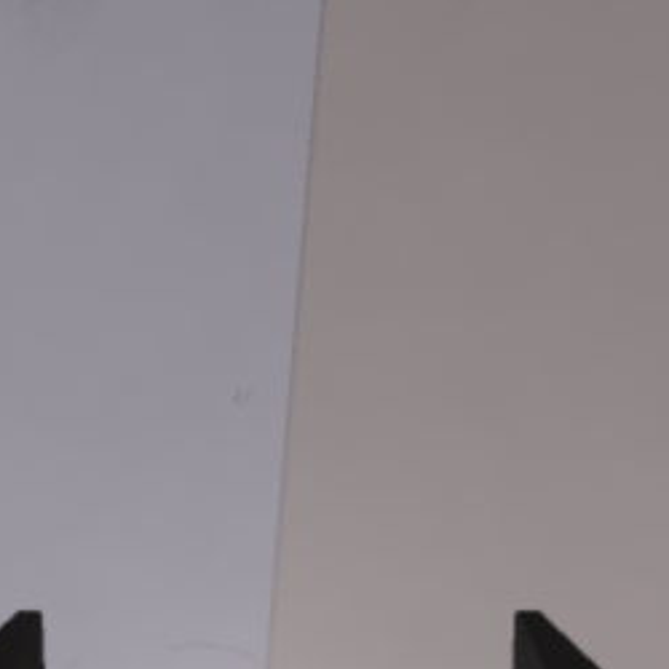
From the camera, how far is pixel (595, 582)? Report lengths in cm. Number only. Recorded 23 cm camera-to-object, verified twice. 23
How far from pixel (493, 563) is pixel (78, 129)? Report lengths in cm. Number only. 11.6
